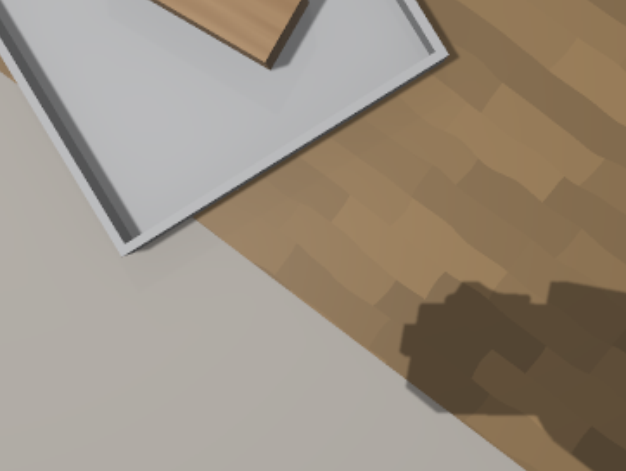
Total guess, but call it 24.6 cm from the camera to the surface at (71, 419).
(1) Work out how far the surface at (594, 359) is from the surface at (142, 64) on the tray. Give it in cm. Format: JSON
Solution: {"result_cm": 21.1}
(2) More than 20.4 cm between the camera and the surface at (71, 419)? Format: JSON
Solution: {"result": true}
